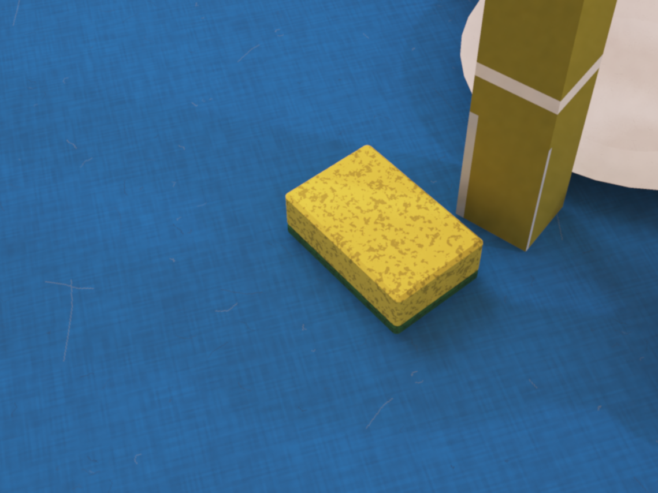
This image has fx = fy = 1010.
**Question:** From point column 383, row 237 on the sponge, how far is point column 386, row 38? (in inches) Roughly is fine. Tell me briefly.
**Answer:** I'd say 7 inches.

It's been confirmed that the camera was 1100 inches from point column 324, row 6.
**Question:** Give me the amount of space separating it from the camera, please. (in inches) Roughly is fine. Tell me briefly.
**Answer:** It looks closer to 26 inches, so I'd double-check that 1100 inches.

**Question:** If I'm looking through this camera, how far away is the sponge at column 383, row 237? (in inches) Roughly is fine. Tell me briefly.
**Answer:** Approximately 20 inches.

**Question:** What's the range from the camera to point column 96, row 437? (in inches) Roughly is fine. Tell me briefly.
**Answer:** Roughly 18 inches.

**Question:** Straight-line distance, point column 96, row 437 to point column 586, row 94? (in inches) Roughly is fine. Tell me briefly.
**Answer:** approx 11 inches

